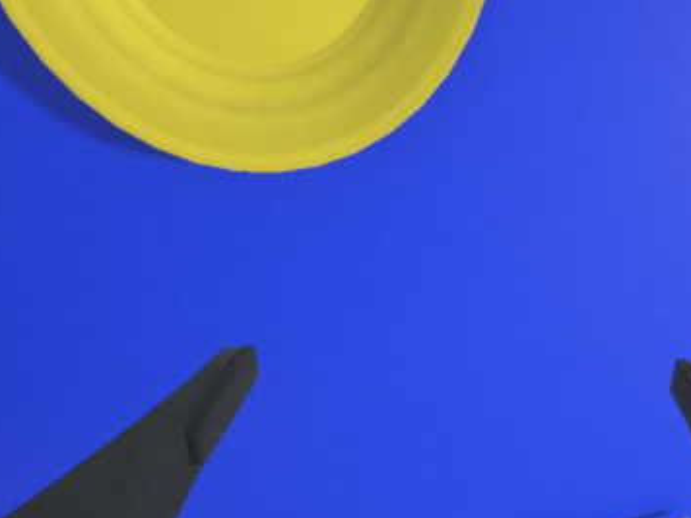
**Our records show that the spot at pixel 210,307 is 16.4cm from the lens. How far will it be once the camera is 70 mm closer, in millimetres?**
94

